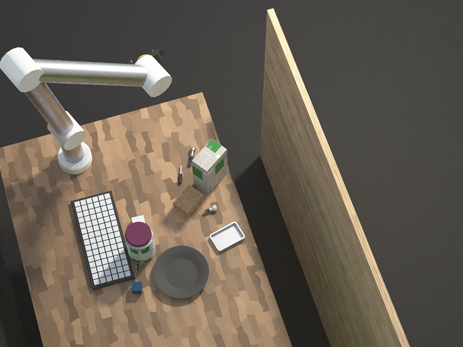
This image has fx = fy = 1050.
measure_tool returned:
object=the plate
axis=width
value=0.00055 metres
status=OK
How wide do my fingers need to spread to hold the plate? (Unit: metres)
That 0.00055 metres doesn't fit this picture. I'd estimate 0.17 metres.
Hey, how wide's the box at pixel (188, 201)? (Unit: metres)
0.09 metres
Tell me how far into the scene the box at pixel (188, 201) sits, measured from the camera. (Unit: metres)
3.22 metres
